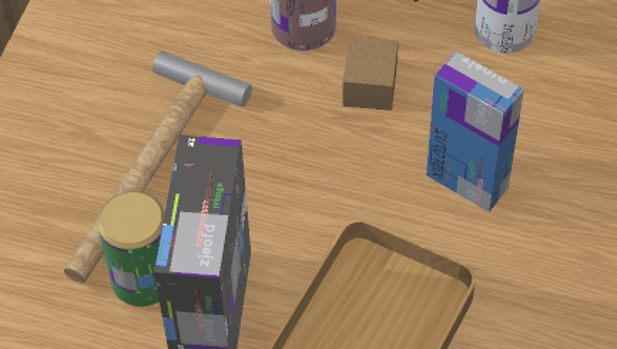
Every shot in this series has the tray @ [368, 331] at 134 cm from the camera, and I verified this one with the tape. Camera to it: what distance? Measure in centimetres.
134 cm
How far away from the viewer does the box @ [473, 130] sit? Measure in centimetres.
133 cm
